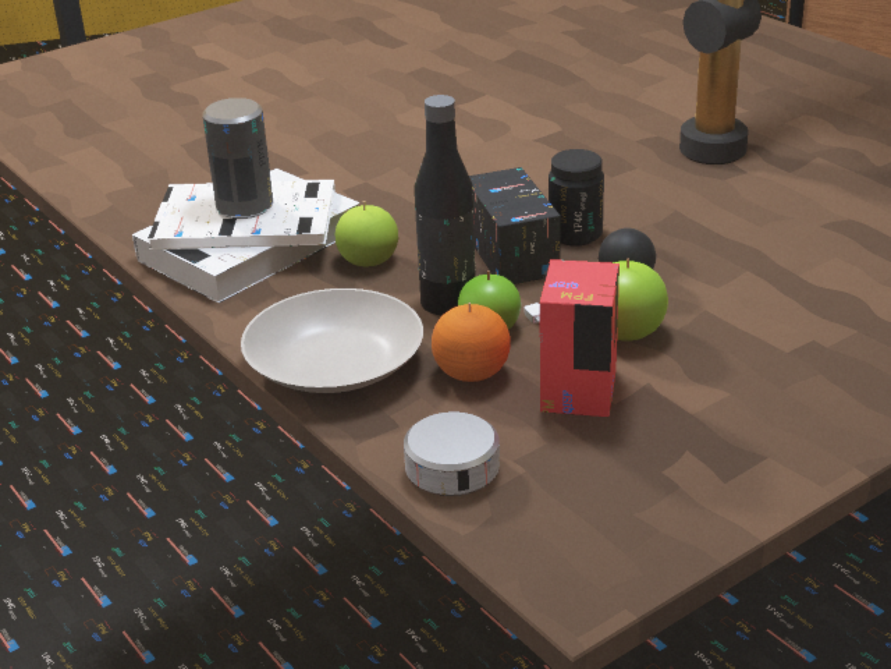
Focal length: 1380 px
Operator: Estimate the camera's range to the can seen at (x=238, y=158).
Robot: 1.51 m
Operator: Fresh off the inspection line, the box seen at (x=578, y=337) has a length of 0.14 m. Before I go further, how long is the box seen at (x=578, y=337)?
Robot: 0.14 m
